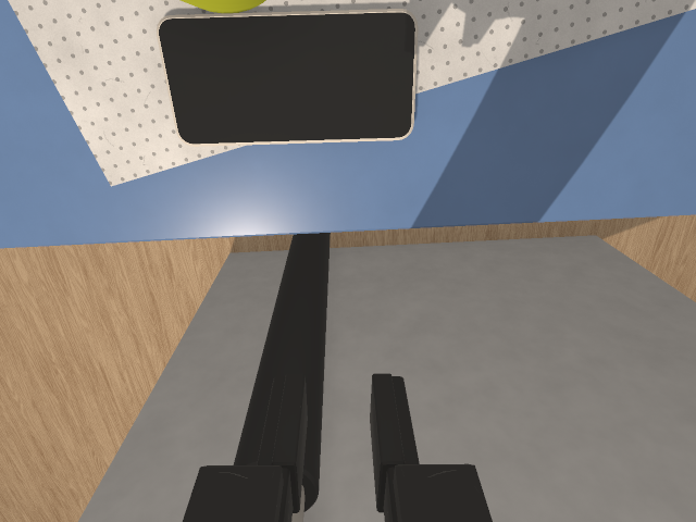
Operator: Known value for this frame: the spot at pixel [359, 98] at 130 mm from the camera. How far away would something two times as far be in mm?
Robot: 260 mm.
